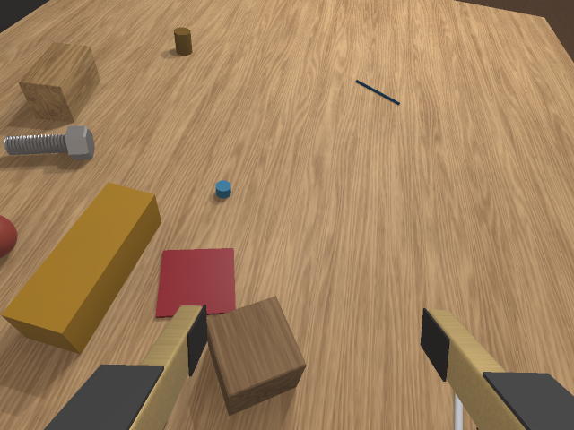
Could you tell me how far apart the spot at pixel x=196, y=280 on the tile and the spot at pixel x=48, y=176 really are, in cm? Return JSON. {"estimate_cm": 20.3}
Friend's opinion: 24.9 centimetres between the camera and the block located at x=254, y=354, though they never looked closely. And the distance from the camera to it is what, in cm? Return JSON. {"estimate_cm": 24.3}
